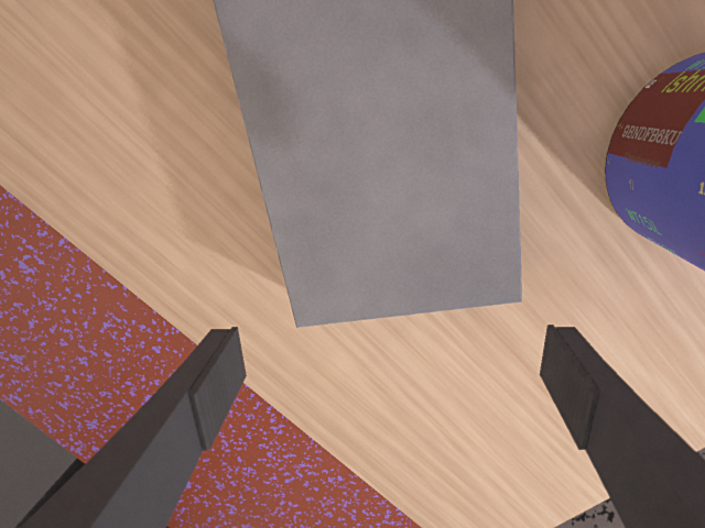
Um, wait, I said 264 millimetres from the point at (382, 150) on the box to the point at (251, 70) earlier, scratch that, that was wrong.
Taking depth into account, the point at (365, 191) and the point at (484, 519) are 212 millimetres apart.
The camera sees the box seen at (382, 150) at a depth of 144 millimetres.
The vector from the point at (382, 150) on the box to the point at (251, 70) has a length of 50 millimetres.
